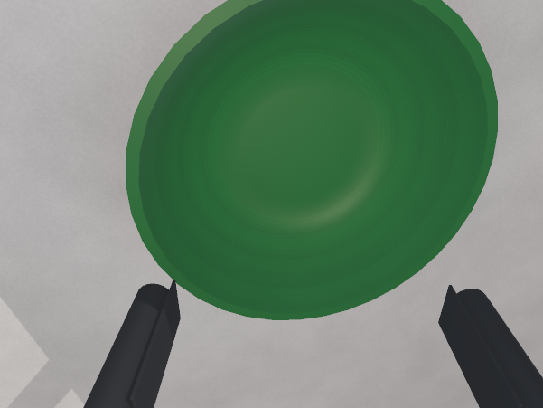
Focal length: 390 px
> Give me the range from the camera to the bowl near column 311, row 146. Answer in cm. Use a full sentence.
Relative to the camera, the bowl near column 311, row 146 sits at a depth of 12.5 centimeters.
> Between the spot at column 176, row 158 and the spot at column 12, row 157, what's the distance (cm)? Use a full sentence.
In the real scene, the spot at column 176, row 158 and the spot at column 12, row 157 are separated by 4.9 centimeters, point to point.
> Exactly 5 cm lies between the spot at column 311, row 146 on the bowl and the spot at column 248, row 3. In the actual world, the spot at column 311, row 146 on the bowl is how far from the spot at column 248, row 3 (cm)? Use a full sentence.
As the crow flies, the spot at column 311, row 146 on the bowl to the spot at column 248, row 3 is 5 centimeters.
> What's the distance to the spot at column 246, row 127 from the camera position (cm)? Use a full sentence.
Along the camera's viewing axis, the spot at column 246, row 127 is 10.8 centimeters out.
